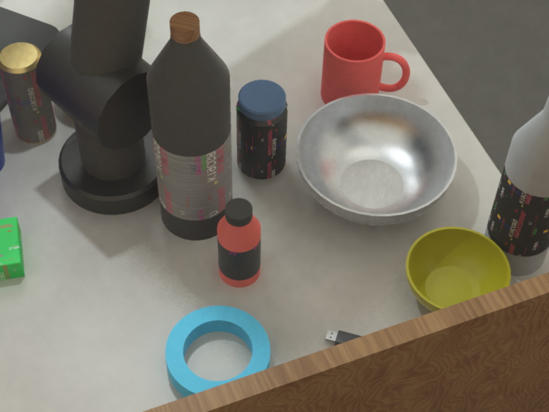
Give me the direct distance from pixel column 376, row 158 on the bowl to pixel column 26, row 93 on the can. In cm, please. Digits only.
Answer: 44.1
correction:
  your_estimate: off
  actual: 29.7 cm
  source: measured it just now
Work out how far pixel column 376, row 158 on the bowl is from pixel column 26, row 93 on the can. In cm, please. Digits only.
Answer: 29.7
